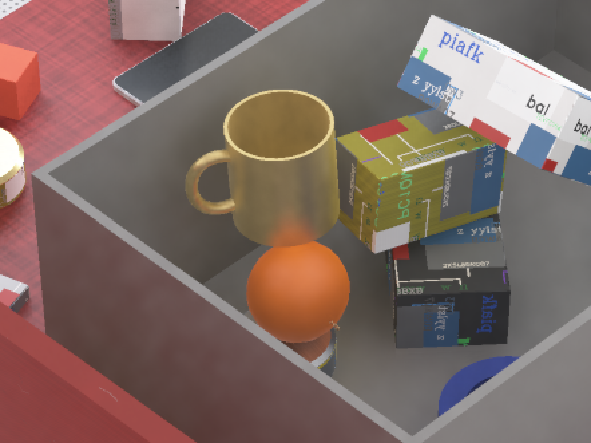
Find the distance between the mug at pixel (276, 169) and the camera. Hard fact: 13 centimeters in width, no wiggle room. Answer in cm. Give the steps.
Physical size: about 13.0 cm (your figure)
Edge pixels: (225, 136), (339, 199)
Size in the image = sqrt((339 - 225)^2 + (199 - 136)^2) = 130 px
Focal length: about 3070 px
Distance = focal length * physical size / size in the image = 3070 * 13.0 / 130 = 307.0 cm
